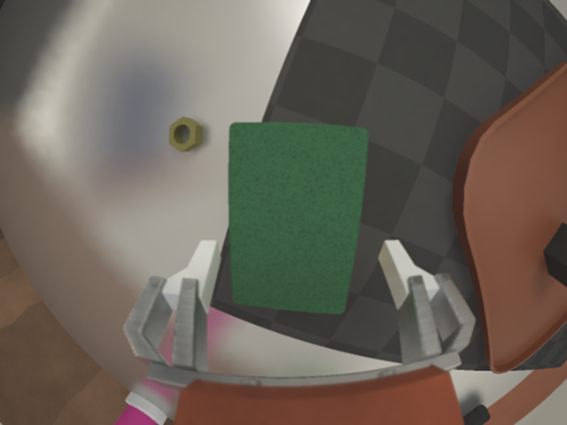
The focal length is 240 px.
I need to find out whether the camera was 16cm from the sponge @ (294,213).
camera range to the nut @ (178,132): 14cm.
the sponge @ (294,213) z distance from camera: 11cm.
